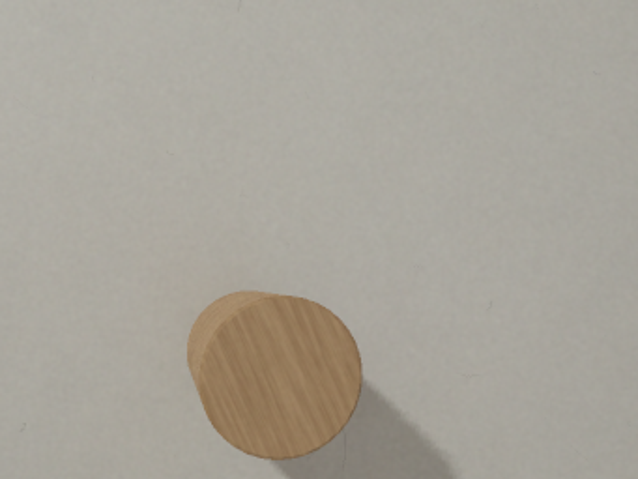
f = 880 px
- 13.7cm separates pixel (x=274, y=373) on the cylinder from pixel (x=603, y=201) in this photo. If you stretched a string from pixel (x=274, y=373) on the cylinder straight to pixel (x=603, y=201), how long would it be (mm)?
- 137mm
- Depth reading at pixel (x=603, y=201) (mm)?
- 264mm
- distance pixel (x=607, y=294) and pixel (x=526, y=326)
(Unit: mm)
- 28mm
